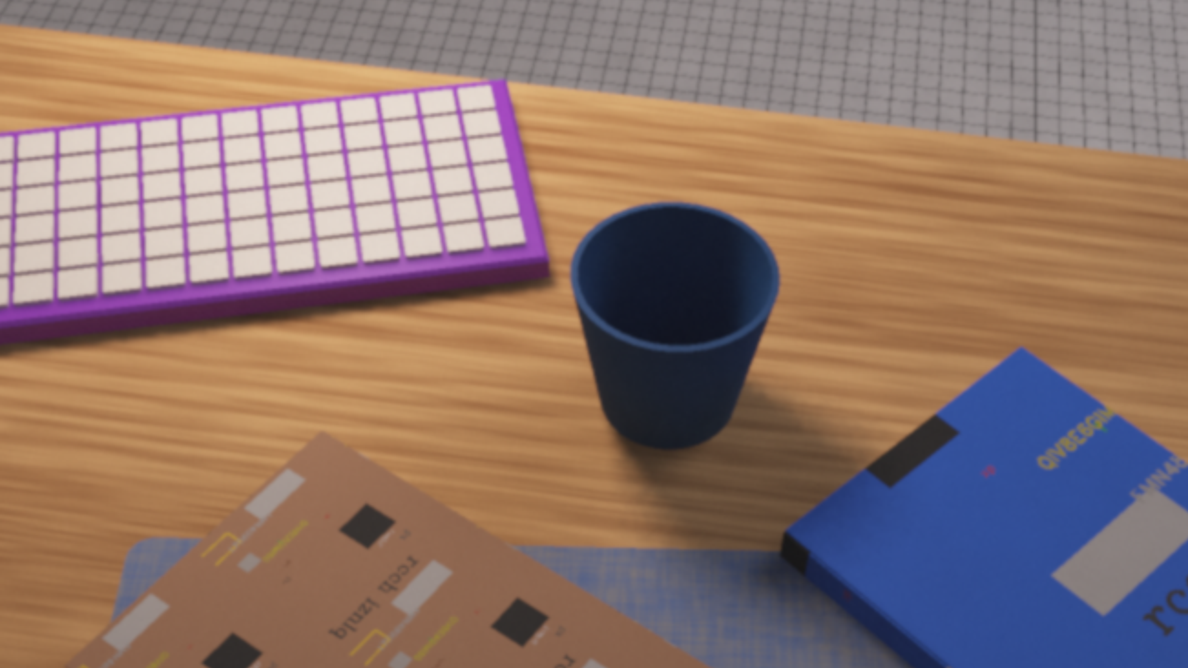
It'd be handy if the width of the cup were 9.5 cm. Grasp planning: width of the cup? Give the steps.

Distance from the camera ≈ 69.1 cm
Endpoints: (571, 286), (754, 355)
Span in pixels = √((754 − 571)² + (355 − 286)²) = 196 px
Focal length ≈ 1730 px
Physical span = distance from the camera × span in pixels ÷ focal length = 69.1 × 196 ÷ 1730 = 7.8 cm
